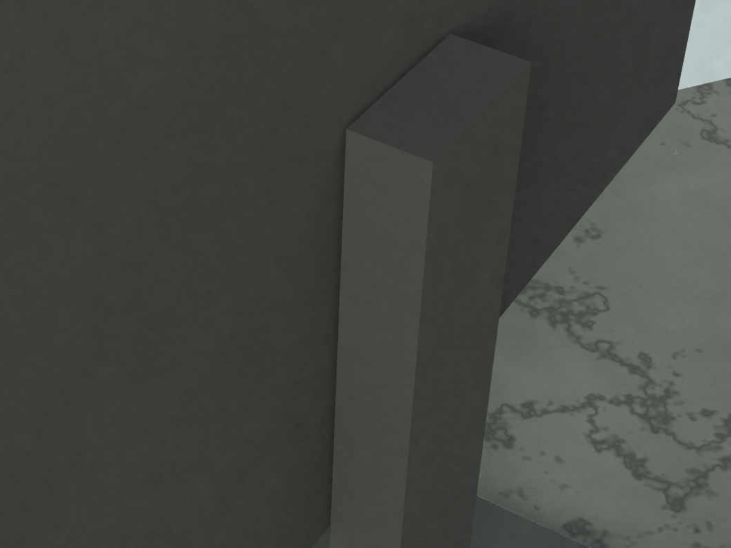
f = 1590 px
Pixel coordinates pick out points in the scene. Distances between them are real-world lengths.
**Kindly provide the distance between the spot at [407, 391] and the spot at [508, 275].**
Approx. 13.8 centimetres.

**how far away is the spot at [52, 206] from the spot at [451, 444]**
Approx. 22 centimetres.

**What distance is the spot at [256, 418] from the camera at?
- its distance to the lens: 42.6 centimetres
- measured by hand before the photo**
42.6 centimetres.

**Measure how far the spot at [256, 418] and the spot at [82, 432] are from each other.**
Approx. 8.6 centimetres.

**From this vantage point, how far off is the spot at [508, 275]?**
Approx. 57.7 centimetres.

